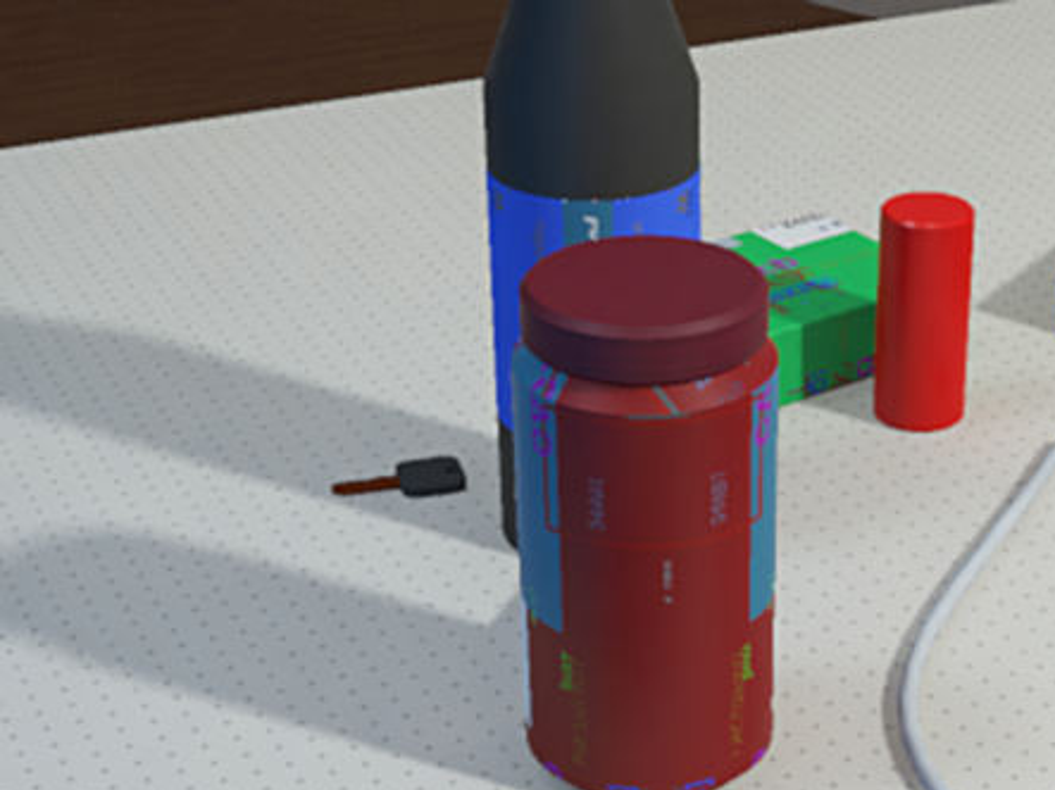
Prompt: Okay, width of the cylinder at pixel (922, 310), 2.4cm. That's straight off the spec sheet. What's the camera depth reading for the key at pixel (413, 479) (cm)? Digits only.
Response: 66.8

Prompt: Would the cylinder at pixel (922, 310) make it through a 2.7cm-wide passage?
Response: yes

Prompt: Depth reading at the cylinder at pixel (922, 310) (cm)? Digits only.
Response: 68.1

